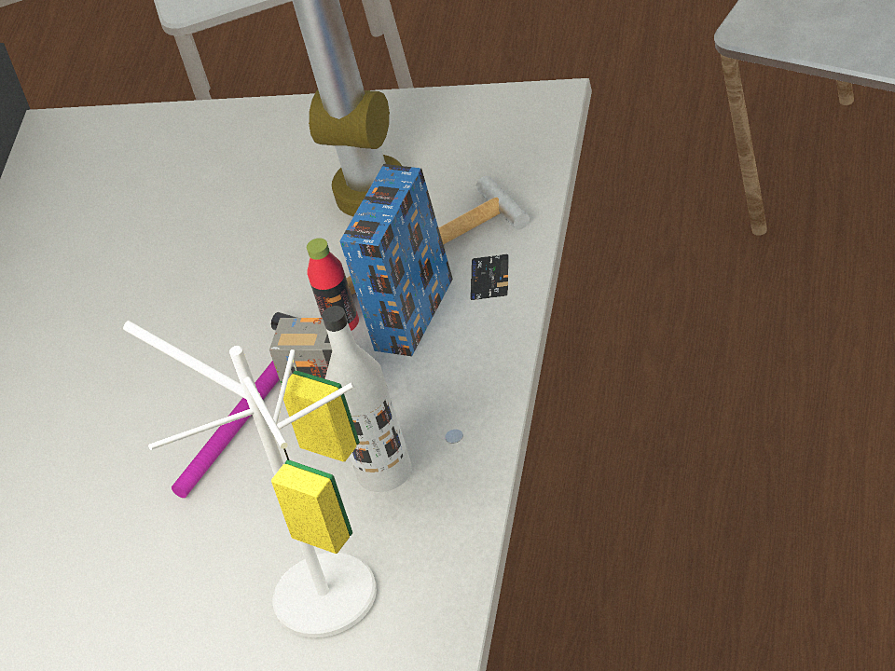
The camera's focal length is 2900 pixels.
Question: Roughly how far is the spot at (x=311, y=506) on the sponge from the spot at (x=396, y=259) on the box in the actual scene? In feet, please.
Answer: 2.2 ft

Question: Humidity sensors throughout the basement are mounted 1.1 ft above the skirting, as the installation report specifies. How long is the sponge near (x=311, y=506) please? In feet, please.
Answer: 0.4 ft

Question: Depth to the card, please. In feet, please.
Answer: 13.6 ft

